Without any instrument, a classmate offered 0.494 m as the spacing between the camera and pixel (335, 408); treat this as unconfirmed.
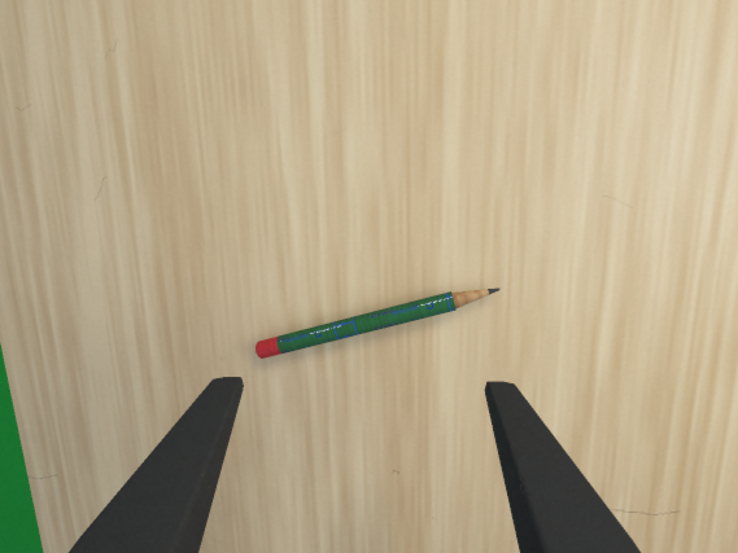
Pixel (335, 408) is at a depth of 0.231 m.
